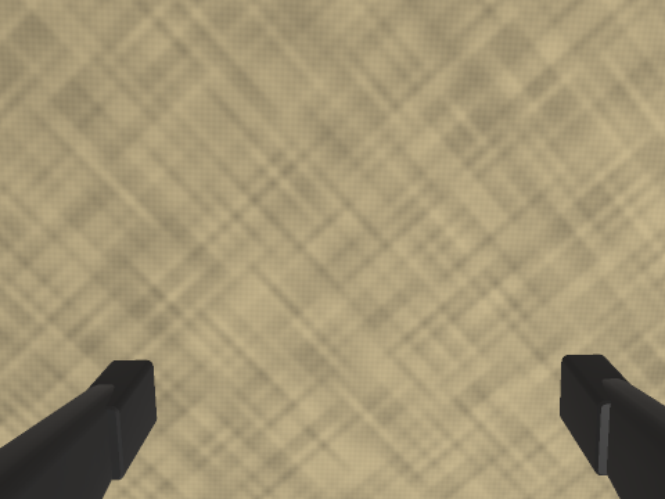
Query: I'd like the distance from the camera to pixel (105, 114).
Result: approx. 21.8cm
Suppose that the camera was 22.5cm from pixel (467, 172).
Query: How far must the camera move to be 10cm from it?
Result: 12.5cm
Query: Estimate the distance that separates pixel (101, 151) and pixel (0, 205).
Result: approx. 3.3cm
